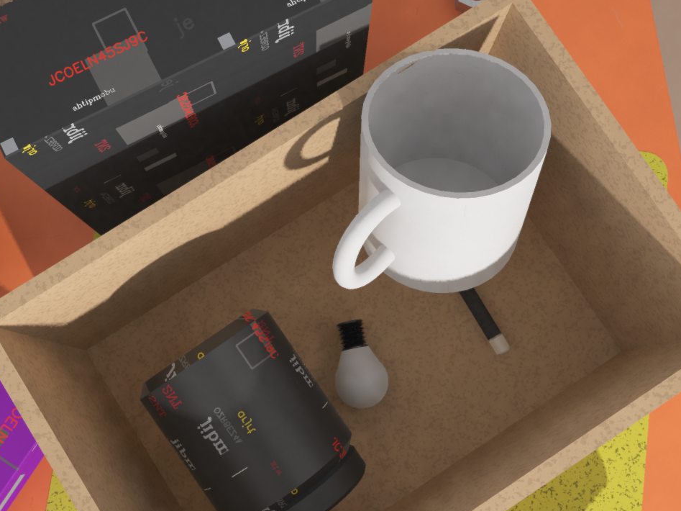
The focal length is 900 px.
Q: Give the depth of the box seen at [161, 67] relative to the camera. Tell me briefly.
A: Relative to the camera, the box seen at [161, 67] sits at a depth of 381 millimetres.
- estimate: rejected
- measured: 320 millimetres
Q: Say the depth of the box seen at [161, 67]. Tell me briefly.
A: The range from the camera to the box seen at [161, 67] is 320 millimetres.
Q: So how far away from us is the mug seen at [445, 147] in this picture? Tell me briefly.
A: The mug seen at [445, 147] sits 411 millimetres from the camera.
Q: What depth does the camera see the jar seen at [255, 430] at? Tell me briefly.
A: Along the camera's viewing axis, the jar seen at [255, 430] is 367 millimetres out.
